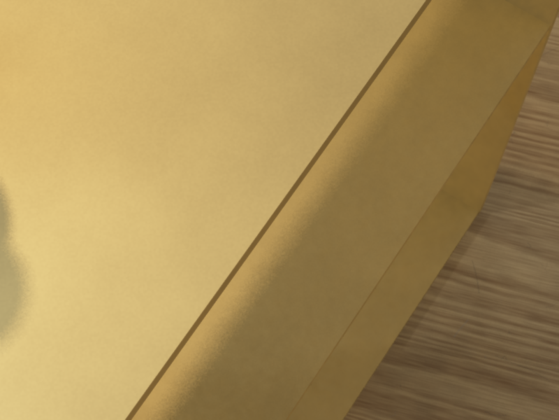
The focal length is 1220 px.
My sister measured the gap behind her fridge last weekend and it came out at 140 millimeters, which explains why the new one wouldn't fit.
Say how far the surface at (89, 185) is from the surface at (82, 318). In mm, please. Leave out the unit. 34
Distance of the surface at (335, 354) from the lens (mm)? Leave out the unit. 808
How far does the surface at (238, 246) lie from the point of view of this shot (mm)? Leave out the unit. 296
